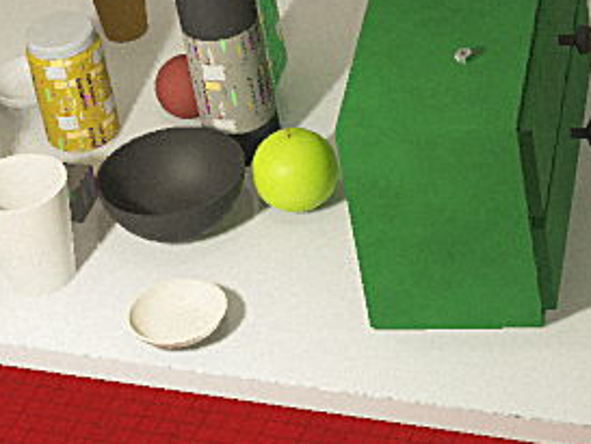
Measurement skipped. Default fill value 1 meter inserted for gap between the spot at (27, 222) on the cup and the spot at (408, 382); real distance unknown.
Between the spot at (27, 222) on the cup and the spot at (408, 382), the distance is 0.4 meters.
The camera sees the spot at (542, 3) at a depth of 2.6 meters.
